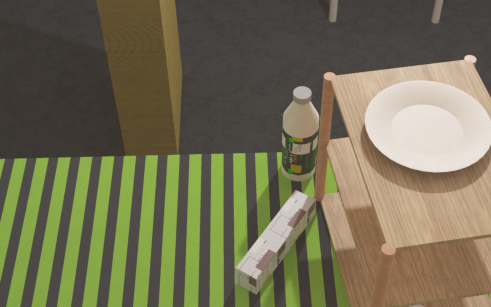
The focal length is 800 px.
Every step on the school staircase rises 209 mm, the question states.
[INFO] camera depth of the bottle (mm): 1341
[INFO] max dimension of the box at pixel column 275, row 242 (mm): 193
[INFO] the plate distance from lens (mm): 1110
